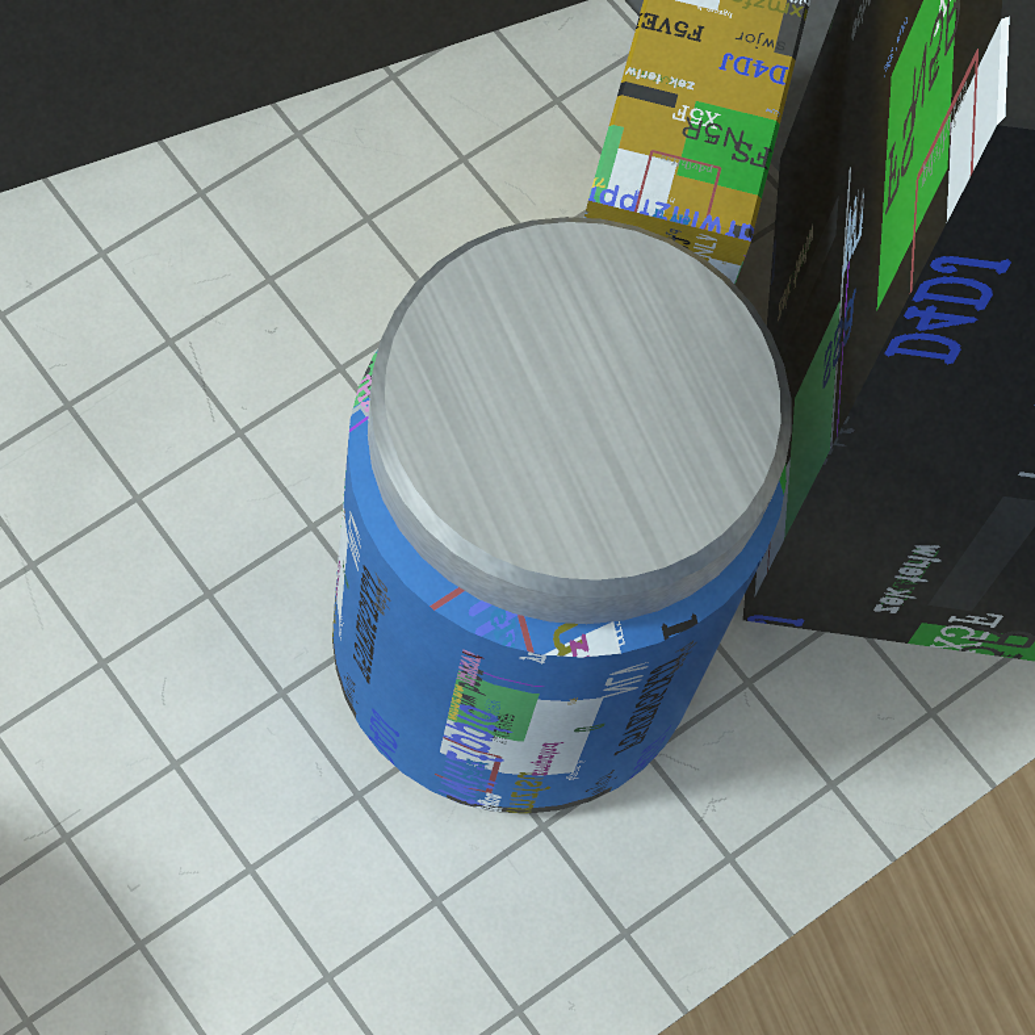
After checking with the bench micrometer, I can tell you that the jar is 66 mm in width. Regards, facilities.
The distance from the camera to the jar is 368 mm.
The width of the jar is 66 mm.
